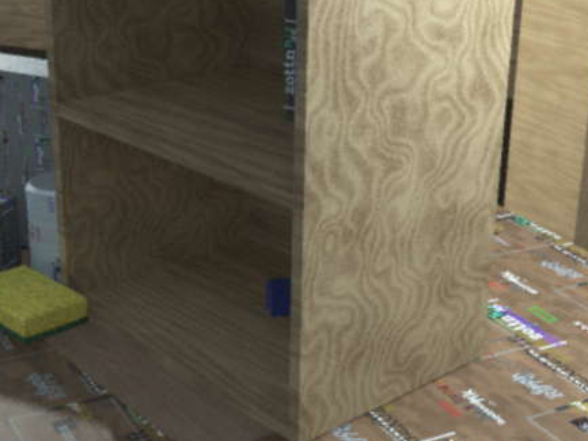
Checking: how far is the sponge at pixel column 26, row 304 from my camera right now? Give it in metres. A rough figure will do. 1.1 metres
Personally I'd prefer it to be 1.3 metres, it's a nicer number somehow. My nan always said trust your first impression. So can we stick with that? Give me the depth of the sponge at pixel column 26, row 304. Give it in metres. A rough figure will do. 1.1 metres
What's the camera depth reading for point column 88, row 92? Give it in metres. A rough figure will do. 1.1 metres
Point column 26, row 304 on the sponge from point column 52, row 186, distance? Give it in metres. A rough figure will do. 0.13 metres
